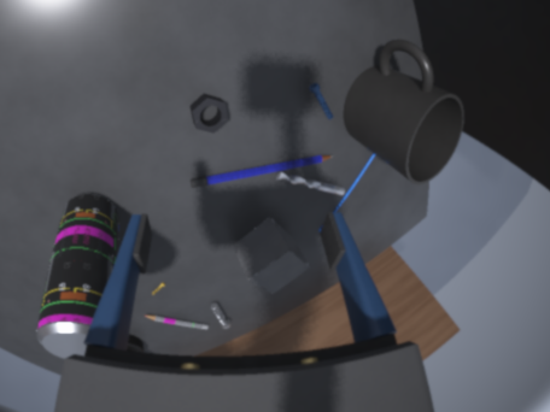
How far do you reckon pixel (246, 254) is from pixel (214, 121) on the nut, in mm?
147
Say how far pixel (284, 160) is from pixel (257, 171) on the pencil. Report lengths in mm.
31
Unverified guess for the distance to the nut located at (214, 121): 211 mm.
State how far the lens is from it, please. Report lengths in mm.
214
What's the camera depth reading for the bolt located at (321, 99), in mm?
242
